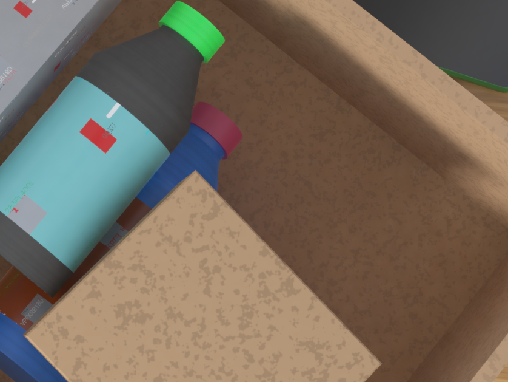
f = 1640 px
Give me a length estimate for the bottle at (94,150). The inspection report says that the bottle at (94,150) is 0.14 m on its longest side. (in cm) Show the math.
Real span ≈ 14.0 cm (given)
There's nothing to calculate: the length is 14.0 cm.
